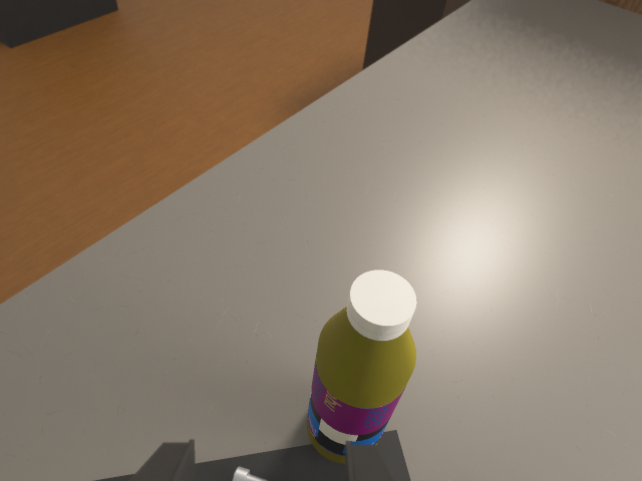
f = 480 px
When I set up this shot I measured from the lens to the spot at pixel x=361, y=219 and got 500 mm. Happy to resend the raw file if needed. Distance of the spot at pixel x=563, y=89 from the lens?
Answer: 701 mm
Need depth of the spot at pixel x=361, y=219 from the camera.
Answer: 500 mm
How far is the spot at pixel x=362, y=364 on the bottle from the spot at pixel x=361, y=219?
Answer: 270 mm
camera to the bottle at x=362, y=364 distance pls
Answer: 244 mm
